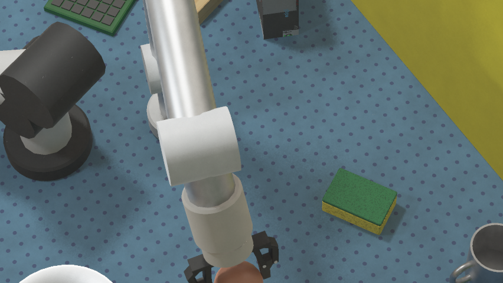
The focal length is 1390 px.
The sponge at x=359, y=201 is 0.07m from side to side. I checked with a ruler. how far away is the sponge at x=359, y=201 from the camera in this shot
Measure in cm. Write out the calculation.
Real span = 7.0 cm, as given
Edges: (349, 222), (368, 179)
Apparent span = √((368 − 349)² + (222 − 179)²) = 47 px
Depth = focal length × real span ÷ apparent span = 1390 × 7.0 ÷ 47 = 207.0 cm
